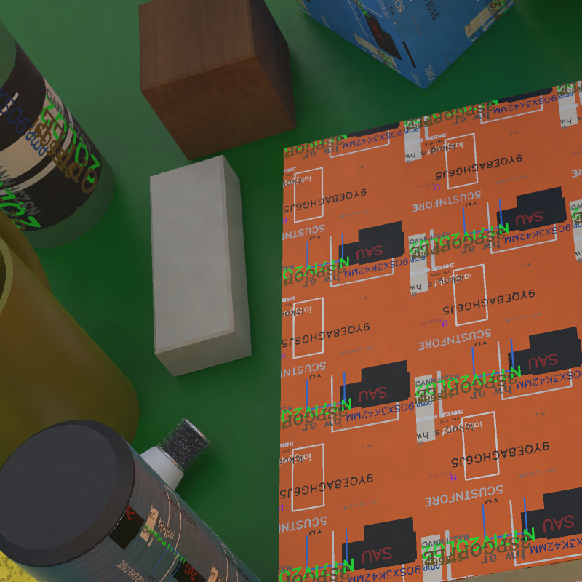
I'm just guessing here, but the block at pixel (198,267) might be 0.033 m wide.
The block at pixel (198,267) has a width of 0.041 m.
